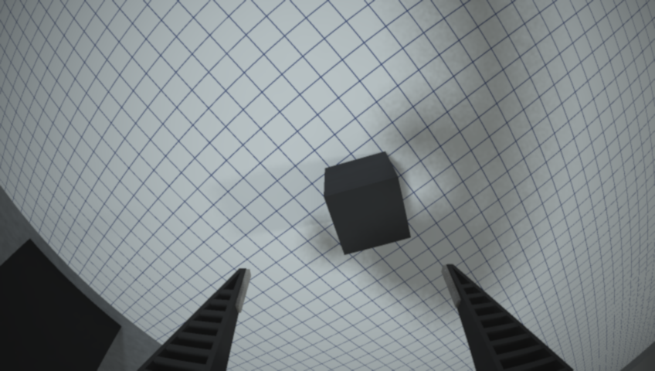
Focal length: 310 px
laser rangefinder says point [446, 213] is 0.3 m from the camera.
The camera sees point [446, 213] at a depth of 0.3 m.
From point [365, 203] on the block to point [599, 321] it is 0.592 m.
